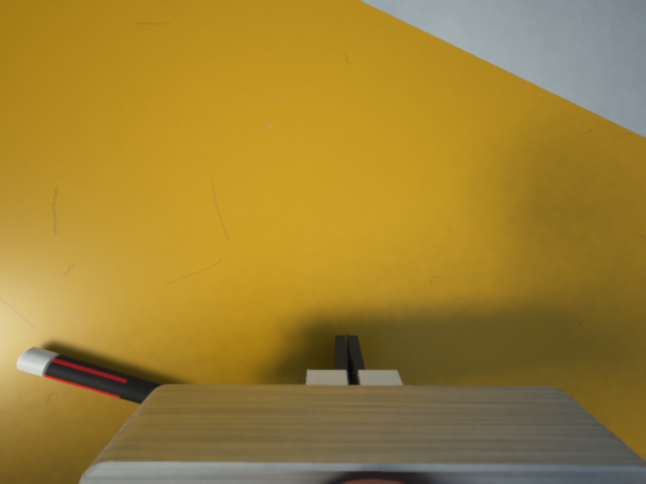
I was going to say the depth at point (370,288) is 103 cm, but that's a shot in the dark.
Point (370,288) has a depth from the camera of 15.9 cm.
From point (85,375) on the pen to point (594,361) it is 25.8 cm.
